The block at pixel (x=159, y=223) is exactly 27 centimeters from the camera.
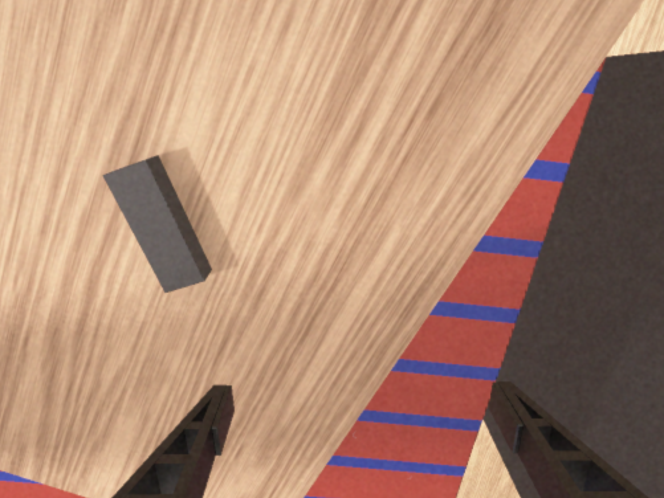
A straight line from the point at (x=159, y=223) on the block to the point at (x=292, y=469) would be 25.7 centimeters long.
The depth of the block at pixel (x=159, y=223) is 27 centimeters.
